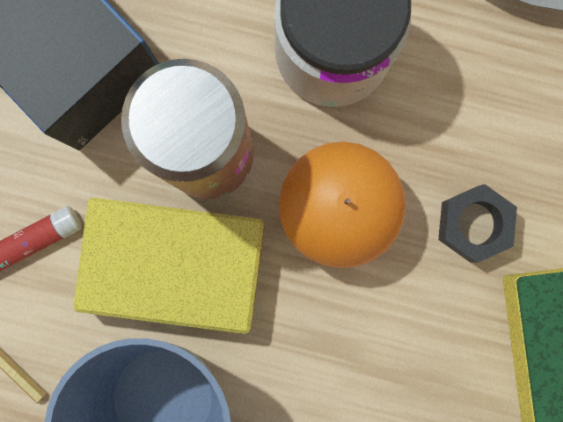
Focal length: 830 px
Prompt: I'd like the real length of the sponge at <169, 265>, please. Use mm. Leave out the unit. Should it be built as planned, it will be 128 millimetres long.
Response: 97

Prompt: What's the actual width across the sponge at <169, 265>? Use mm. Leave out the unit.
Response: 63

